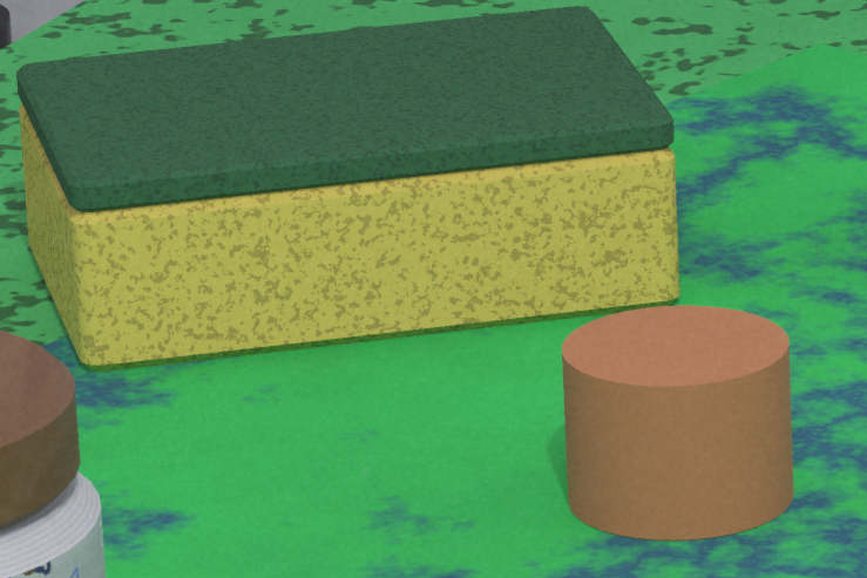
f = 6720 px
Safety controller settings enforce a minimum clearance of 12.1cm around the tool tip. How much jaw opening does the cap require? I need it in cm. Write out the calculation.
Distance from the camera ~ 113.0 cm
Opposite edges: (565, 427), (790, 419)
Size in the image = sqrt((790 - 565)**2 + (427 - 419)**2) = 225 px
Real size = distance from the camera * size in the image / focal length = 113.0 * 225 / 6720 = 3.8 cm
